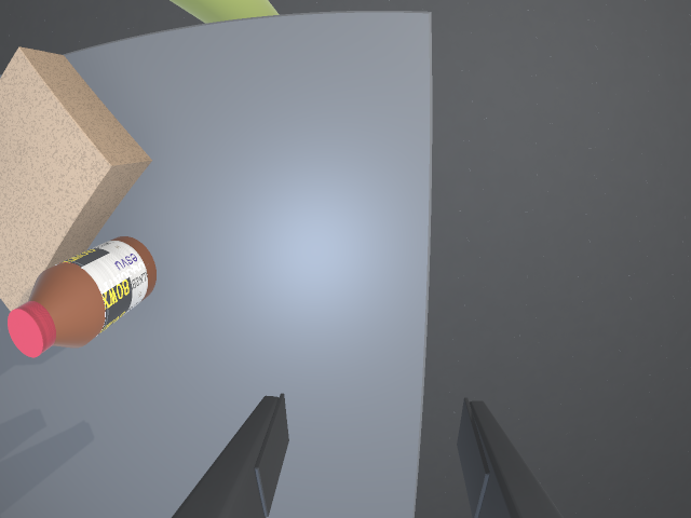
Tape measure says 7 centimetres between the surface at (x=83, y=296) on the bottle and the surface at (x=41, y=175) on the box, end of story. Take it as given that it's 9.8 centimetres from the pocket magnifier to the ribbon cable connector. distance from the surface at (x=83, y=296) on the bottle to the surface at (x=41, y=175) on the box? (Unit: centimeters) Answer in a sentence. The answer is 7 centimetres.
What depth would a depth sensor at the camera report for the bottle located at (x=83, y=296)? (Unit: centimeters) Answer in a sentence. The camera is 16.3 centimetres from the bottle located at (x=83, y=296).
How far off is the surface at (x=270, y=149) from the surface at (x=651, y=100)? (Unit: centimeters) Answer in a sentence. I get 99.9 centimetres.
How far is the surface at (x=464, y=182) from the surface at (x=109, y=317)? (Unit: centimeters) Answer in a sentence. I get 80 centimetres.
